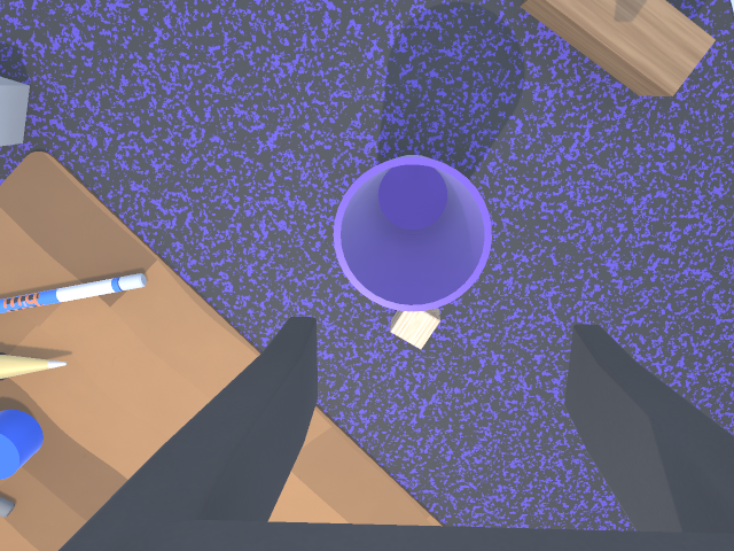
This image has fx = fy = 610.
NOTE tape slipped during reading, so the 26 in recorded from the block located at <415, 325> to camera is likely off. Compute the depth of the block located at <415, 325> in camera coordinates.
14 in

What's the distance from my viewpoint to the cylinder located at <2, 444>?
15.4 in

